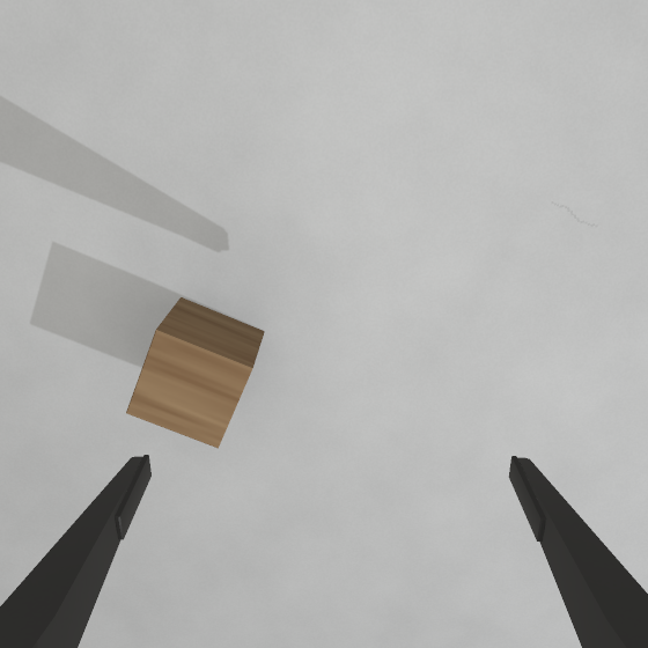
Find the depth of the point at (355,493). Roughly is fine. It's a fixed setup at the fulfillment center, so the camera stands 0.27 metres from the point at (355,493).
Based on your figure, 0.27 metres.
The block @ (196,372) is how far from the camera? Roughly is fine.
It's 0.21 metres away.
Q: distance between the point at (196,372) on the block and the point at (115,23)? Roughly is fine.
It comes to 0.12 metres.
